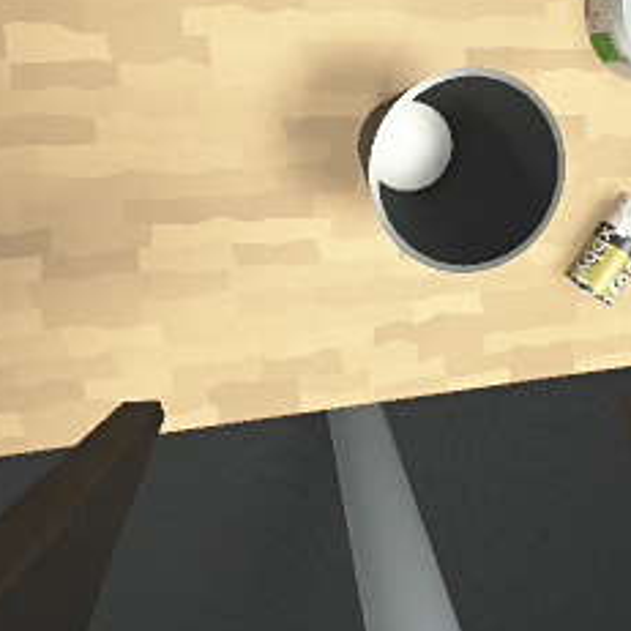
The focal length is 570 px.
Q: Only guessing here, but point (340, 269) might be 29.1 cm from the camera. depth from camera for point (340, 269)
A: 32 cm
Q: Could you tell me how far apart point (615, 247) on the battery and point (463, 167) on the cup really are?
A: 10.3 cm
